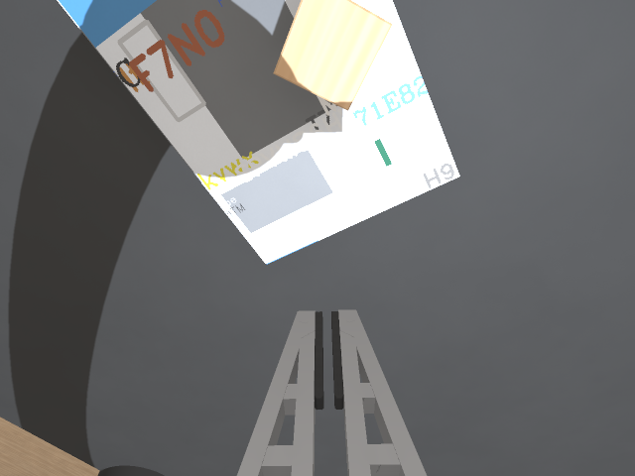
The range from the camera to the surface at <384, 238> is 9.6 inches.
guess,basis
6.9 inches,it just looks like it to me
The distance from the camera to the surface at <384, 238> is 9.6 inches.
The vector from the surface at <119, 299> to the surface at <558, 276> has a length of 12.3 inches.
